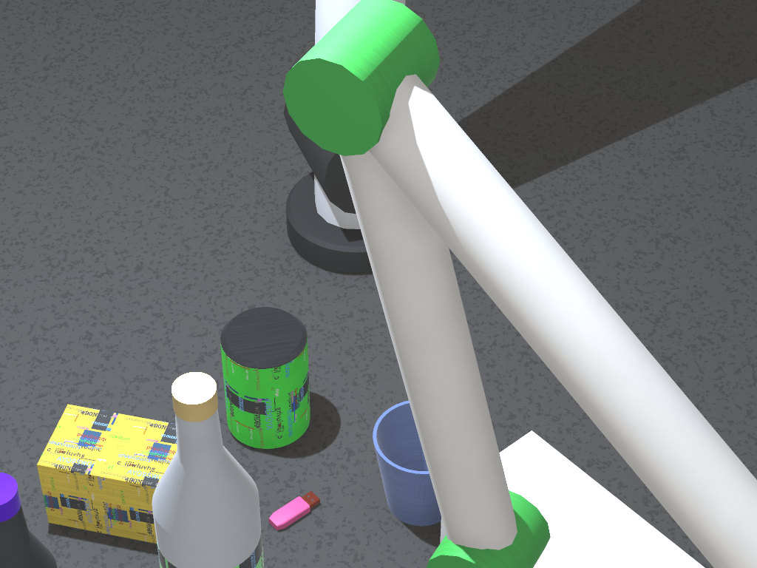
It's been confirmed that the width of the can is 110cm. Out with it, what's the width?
110cm can't be right. It looks like about 7.2cm.

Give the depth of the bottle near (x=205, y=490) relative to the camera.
Approximately 115cm.

